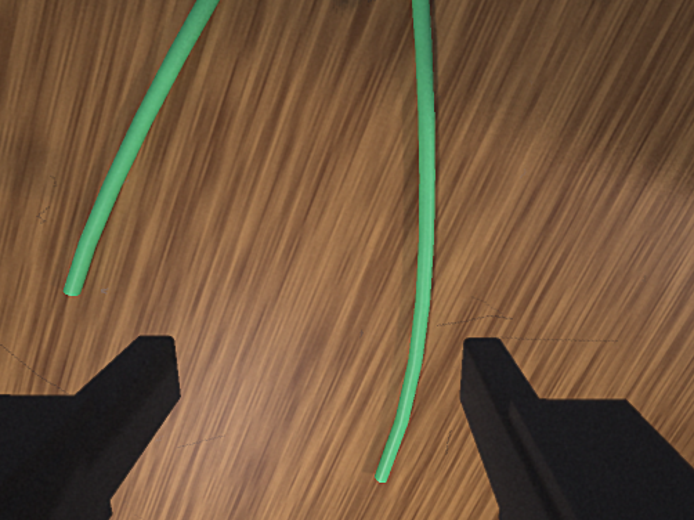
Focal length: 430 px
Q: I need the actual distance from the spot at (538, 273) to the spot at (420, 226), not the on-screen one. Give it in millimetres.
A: 62 mm
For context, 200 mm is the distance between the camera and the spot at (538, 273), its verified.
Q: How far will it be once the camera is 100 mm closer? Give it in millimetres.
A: 100 mm
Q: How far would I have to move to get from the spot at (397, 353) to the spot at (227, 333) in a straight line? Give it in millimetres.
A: 83 mm
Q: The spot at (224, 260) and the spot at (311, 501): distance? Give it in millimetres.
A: 140 mm
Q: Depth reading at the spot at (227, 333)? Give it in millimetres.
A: 209 mm
